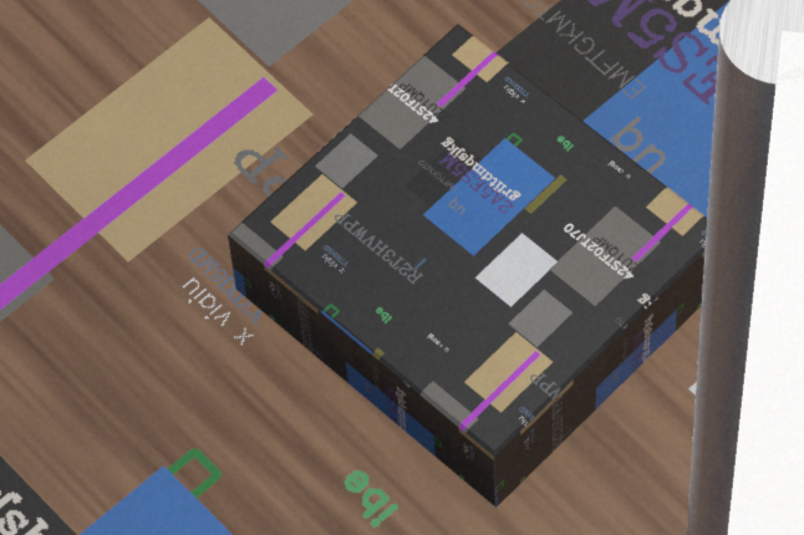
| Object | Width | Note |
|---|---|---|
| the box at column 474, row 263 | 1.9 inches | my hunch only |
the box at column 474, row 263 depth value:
34.2 inches.
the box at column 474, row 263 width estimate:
3.4 inches.
